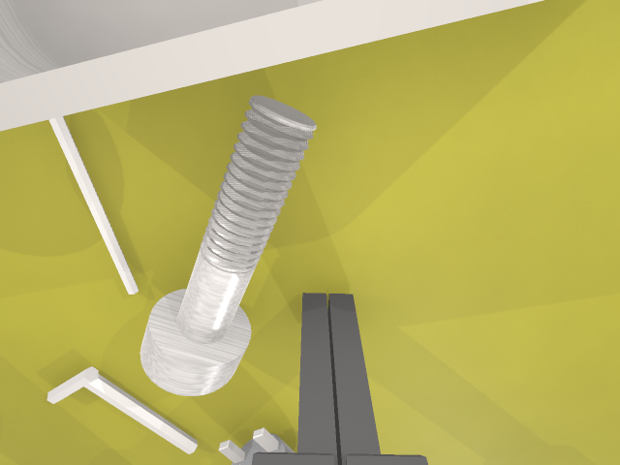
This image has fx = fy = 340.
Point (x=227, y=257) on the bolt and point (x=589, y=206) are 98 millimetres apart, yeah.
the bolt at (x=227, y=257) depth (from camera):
78 millimetres.
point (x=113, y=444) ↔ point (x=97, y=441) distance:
7 millimetres.
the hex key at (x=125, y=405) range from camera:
130 millimetres.
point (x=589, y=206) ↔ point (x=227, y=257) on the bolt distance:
98 millimetres.
